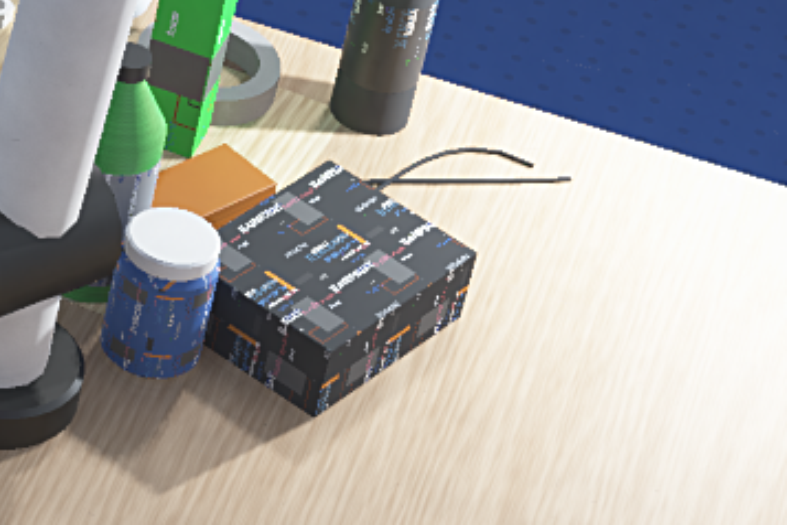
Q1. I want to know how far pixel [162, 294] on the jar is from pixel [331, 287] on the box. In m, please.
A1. 0.13m

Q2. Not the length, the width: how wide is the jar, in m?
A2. 0.07m

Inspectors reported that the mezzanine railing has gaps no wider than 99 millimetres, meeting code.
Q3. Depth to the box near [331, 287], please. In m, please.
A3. 2.98m

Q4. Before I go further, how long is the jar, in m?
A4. 0.11m

